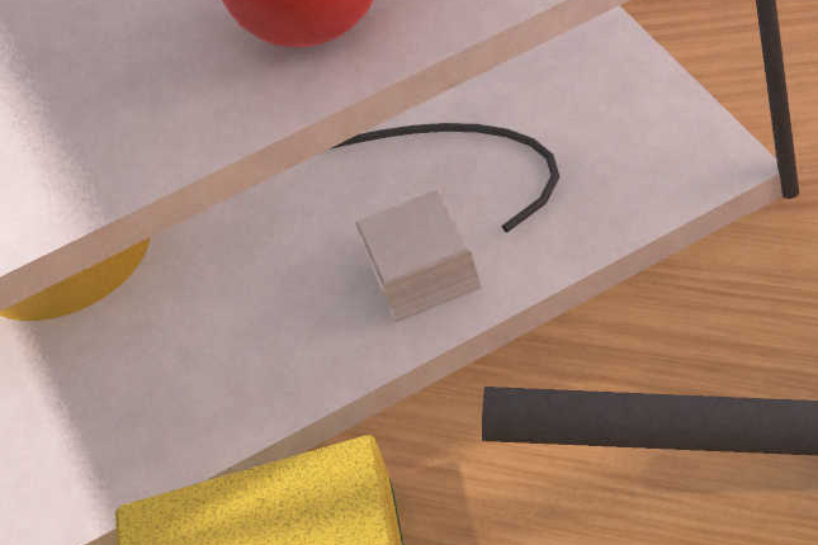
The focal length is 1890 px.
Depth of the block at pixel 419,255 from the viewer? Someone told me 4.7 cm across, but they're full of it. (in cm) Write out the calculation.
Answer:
Actual size ≈ 4.3 cm
Opposite edges: (374, 272), (463, 237)
Size in the image = √((463 - 374)² + (272 - 237)²) = 96 px
Depth = focal length · actual size / size in the image = 1890 · 4.3 / 96 = 84.7 cm
